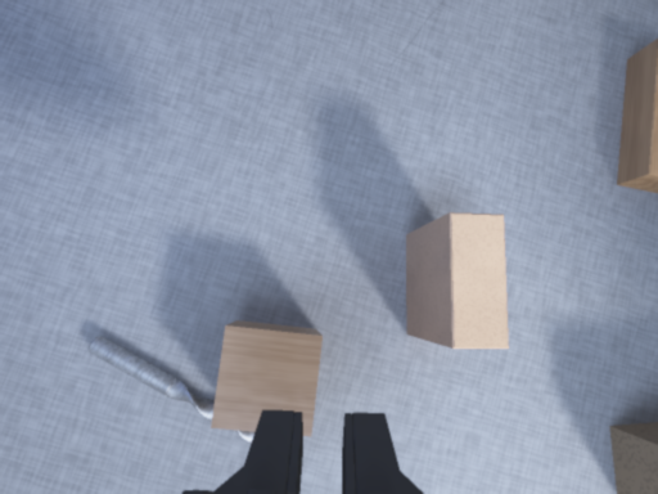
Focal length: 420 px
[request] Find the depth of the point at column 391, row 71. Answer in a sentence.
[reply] Measured from the camera, the point at column 391, row 71 is 286 millimeters away.
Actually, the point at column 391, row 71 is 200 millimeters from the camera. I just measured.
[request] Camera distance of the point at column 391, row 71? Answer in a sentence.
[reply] The distance from the camera to the point at column 391, row 71 is 200 millimeters.
